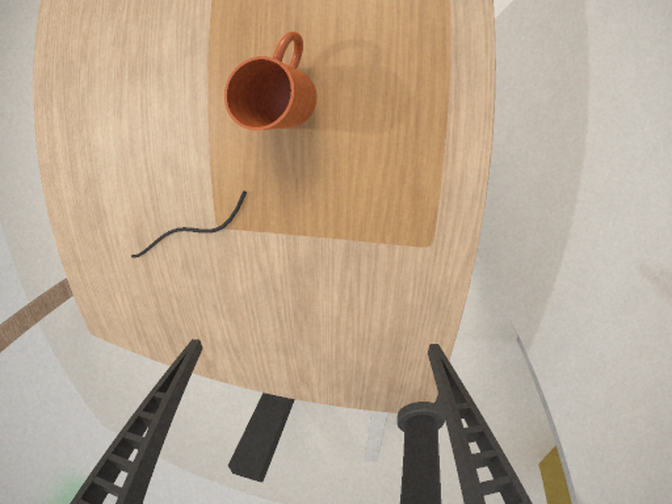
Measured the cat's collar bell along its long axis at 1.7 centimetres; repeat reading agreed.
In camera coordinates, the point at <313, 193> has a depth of 36.4 centimetres.
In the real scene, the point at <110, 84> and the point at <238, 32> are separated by 25.4 centimetres, point to point.
